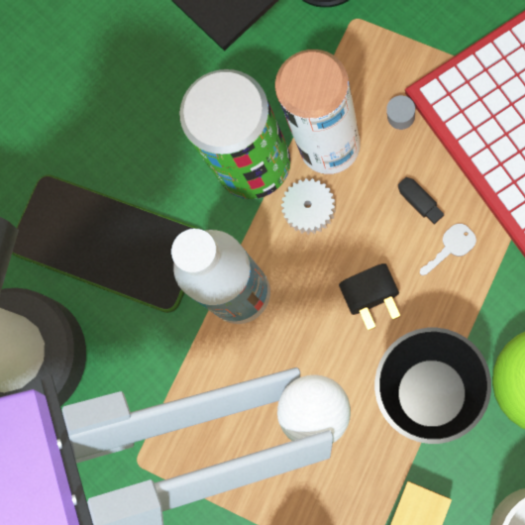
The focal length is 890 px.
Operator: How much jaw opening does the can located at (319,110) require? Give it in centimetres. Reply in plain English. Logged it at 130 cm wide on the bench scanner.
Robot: Roughly 5.1 cm. The 130 cm figure must have the wrong number or unit.
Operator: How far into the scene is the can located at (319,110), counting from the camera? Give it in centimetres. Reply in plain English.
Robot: 63.2 cm, roughly.
